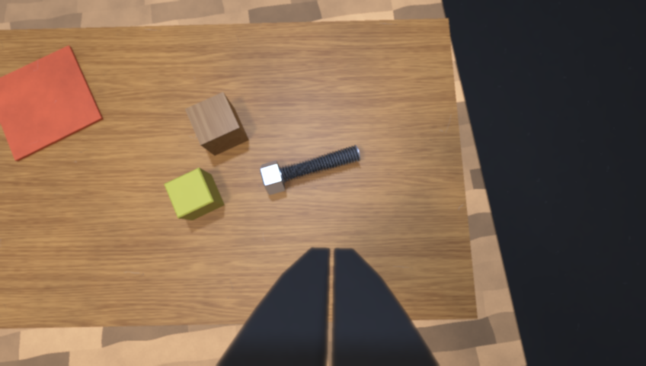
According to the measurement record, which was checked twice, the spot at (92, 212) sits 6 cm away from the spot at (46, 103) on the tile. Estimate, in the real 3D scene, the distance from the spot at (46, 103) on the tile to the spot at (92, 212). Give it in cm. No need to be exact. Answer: 6 cm
